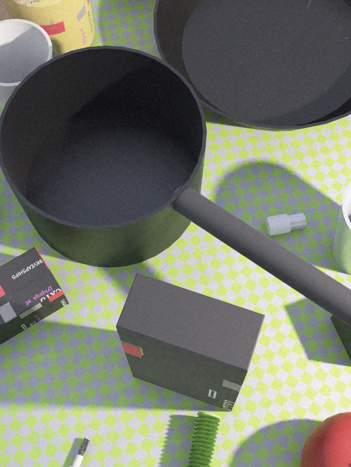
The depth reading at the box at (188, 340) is 0.444 m.
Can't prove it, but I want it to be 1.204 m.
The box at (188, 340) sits 0.444 m from the camera.
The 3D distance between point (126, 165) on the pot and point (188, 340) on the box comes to 0.268 m.
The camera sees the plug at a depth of 0.637 m.
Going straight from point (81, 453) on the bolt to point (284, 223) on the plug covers 0.26 m.
